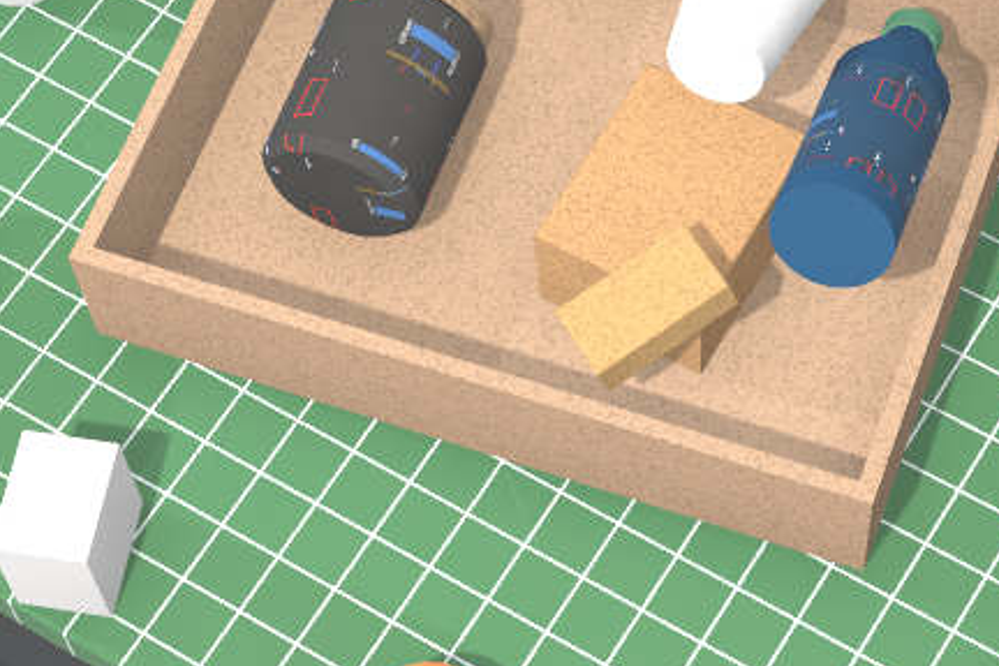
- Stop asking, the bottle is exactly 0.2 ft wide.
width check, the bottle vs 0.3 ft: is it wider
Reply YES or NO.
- NO.
